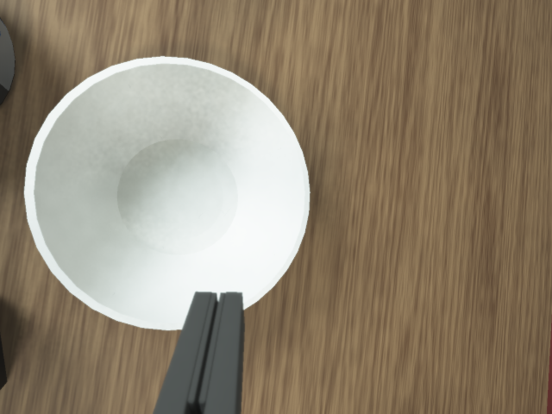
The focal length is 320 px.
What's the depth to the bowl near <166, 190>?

7in.

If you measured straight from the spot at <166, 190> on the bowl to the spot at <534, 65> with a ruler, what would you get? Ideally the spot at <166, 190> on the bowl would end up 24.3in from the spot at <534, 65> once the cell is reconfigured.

14.6in.

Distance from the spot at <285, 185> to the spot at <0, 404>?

7in.

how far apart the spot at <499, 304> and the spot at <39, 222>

13.7in.

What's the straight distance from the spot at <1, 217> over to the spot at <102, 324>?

2.8in.

